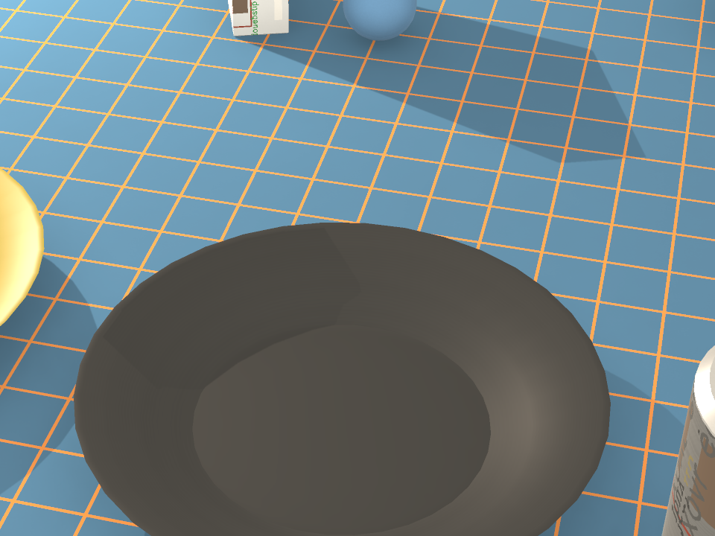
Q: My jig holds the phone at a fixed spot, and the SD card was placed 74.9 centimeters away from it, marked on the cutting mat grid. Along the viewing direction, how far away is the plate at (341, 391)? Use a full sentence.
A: The camera sees the plate at (341, 391) at a depth of 63.4 centimeters.
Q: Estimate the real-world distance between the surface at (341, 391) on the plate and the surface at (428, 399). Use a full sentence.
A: The distance from the surface at (341, 391) on the plate to the surface at (428, 399) is 3.5 centimeters.
